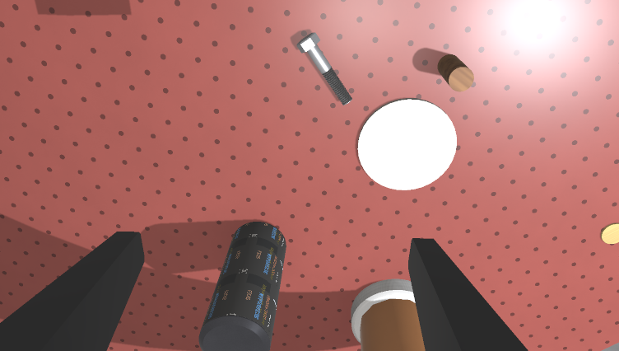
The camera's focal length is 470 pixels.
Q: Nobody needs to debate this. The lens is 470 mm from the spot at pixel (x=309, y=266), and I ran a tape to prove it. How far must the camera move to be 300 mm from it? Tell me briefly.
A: Going by the figure you gave, it's 170 mm.
